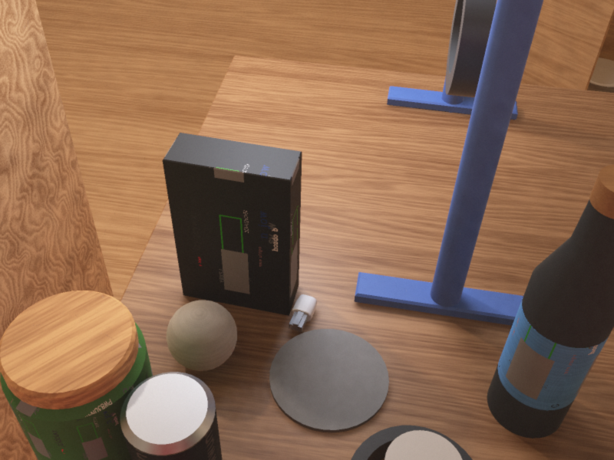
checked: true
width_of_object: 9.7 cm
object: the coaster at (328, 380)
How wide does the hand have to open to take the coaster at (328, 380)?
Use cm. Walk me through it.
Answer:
Real span: about 9.7 cm, as given
No estimate is needed, so the answer is 9.7 cm.
